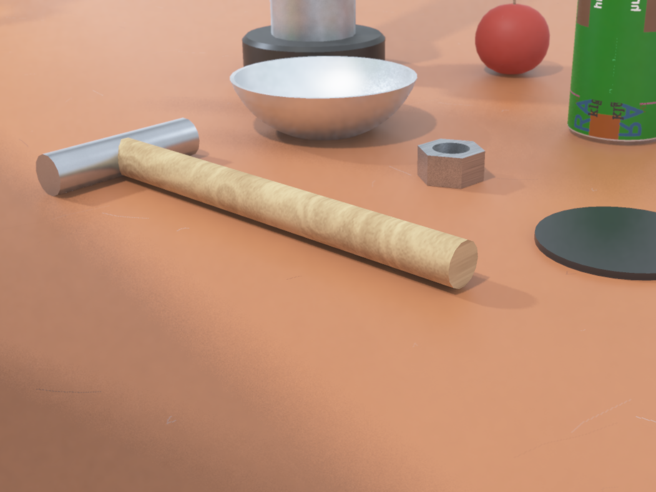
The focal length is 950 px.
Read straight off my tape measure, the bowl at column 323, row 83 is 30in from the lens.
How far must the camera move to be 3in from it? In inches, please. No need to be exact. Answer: 27in
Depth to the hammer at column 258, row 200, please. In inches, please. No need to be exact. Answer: around 21in
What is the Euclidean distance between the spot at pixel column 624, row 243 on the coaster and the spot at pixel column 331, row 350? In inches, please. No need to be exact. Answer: around 7in
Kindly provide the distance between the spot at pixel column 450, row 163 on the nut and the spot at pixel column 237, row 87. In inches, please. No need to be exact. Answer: around 7in
